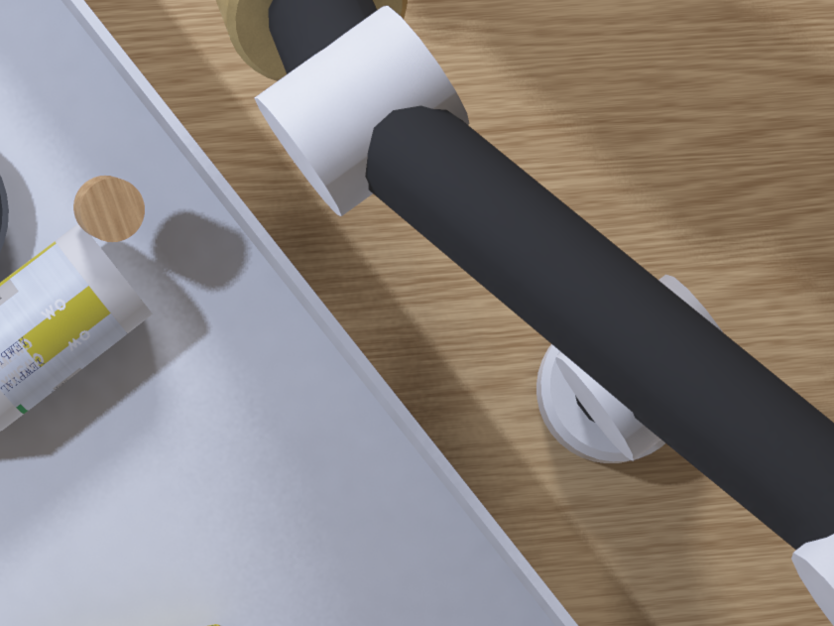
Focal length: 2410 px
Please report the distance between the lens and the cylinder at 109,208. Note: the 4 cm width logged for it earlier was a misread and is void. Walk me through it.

Real size ~ 3.2 cm
Opposite edges: (78, 192), (140, 223)
Size in pixels = sqrt((140 - 78)**2 + (223 - 192)**2) = 69 px
Distance = focal length * real size / size in pixels = 2410 * 3.2 / 69 = 111.8 cm
